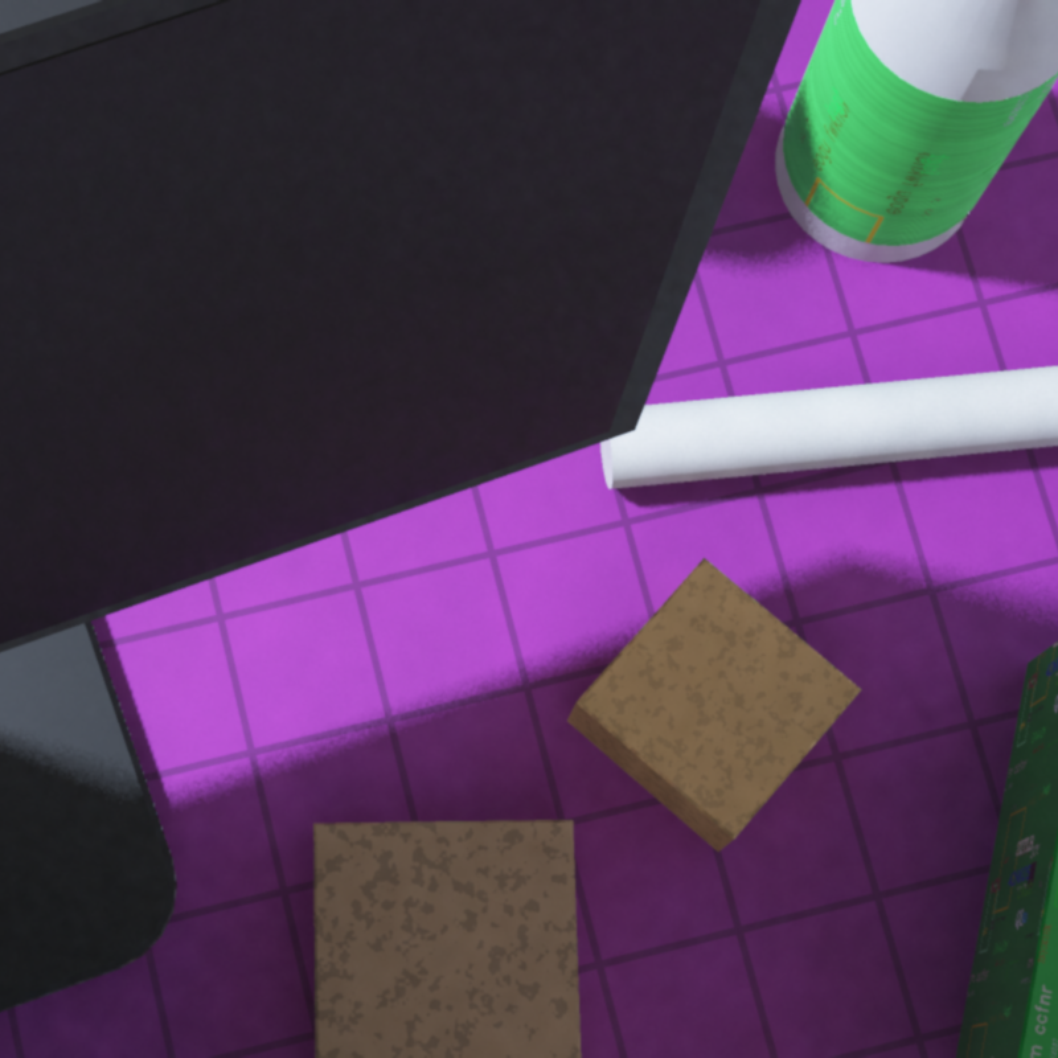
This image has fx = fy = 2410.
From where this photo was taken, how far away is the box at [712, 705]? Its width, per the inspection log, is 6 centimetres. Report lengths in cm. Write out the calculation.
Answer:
Real span = 6.0 cm, as given
Edges: (634, 636), (790, 771)
Span in pixels = √((790 − 634)² + (771 − 636)²) = 206 px
Depth = focal length × real span / span in pixels = 2410 × 6.0 / 206 = 70.2 cm
